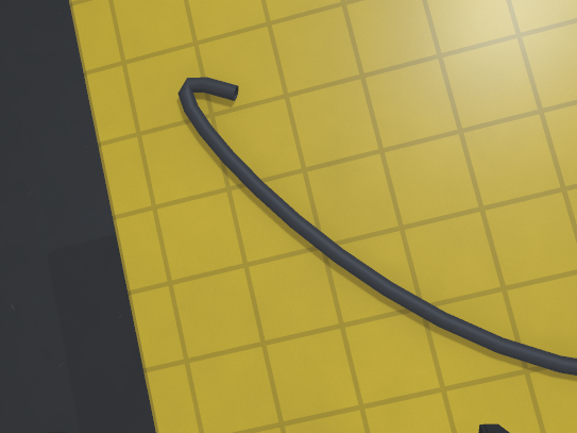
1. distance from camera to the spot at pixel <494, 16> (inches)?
Approx. 10.1 in.
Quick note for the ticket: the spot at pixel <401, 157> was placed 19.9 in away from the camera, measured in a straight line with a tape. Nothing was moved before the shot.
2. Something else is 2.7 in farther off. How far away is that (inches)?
22.6 in.
